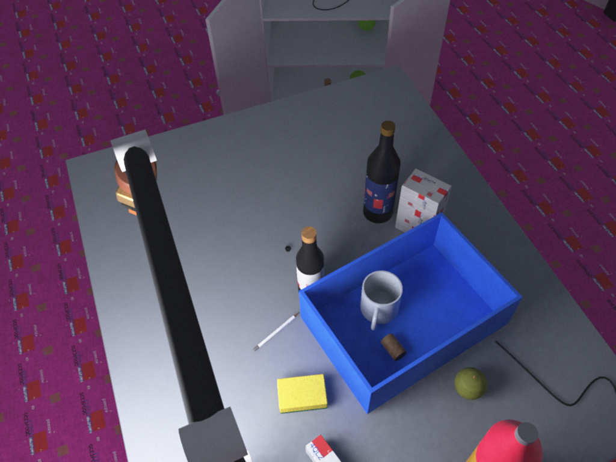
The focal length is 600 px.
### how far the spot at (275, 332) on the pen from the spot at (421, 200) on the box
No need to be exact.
~17 inches.

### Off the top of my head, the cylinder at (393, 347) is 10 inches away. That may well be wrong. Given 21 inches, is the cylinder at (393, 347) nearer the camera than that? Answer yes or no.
No.

